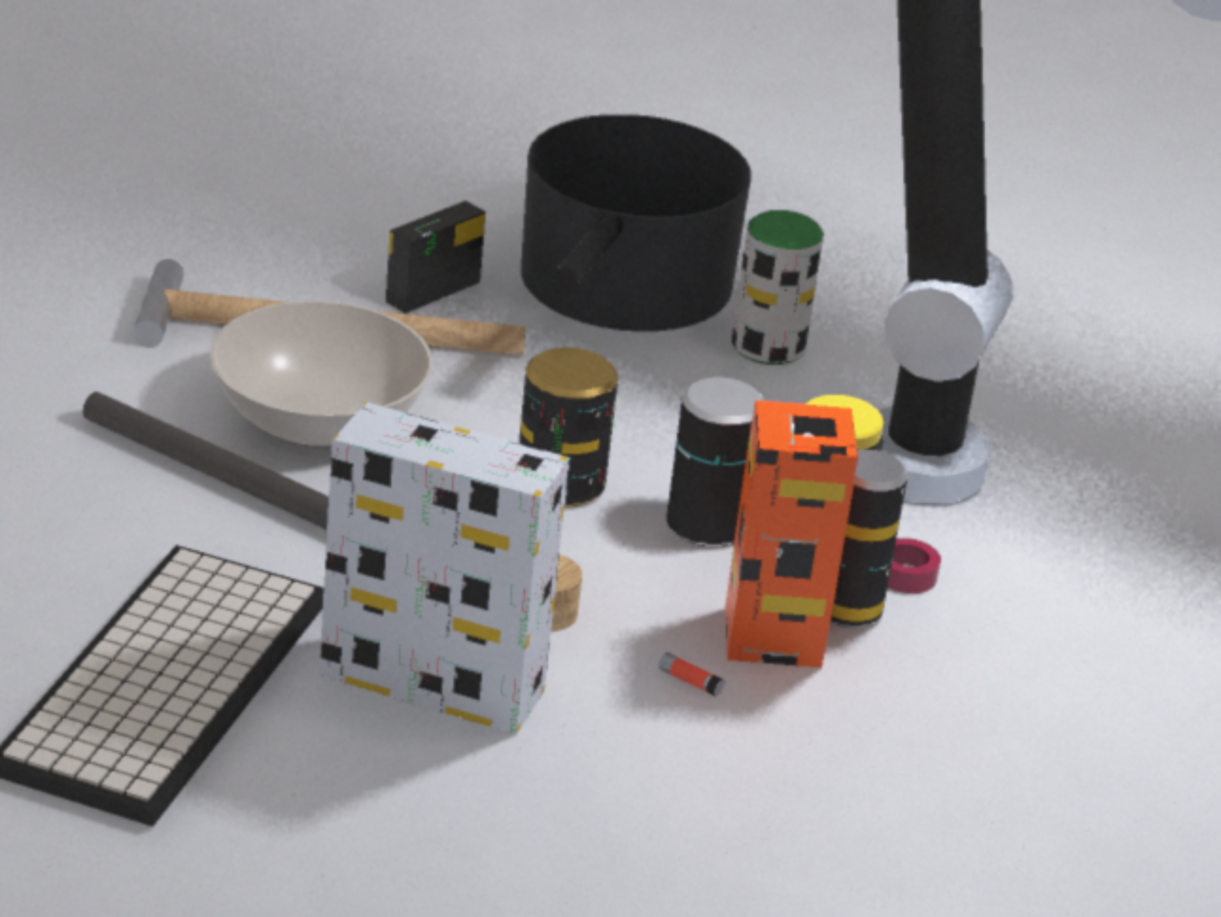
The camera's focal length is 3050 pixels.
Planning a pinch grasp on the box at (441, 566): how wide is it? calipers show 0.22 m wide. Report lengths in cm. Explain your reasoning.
Actual size ≈ 22.0 cm (given)
Answer: 22.0 cm
